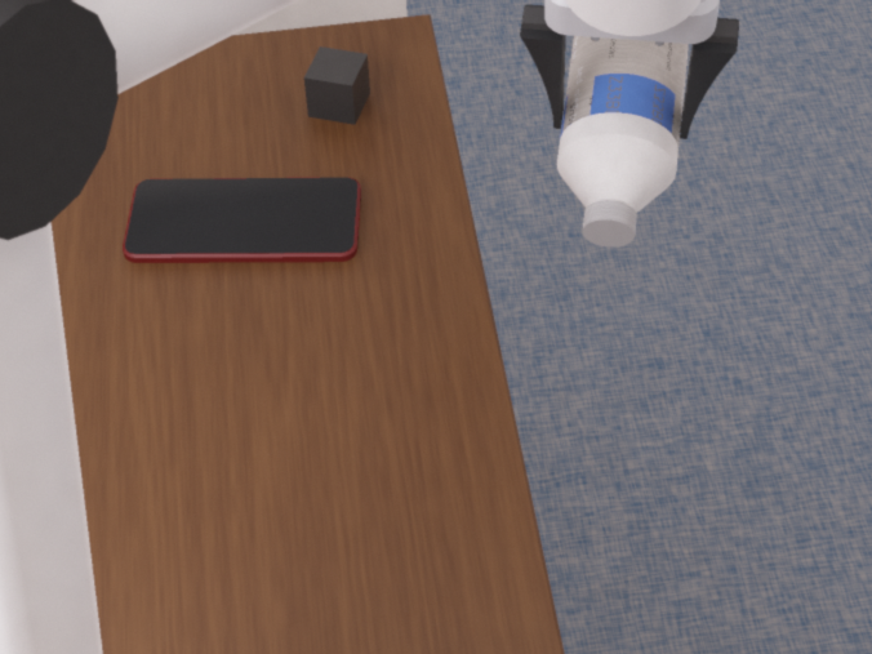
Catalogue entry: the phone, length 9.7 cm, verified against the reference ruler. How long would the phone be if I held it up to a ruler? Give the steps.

True span = 9.7 cm (from the question)
So the length is 9.7 cm.
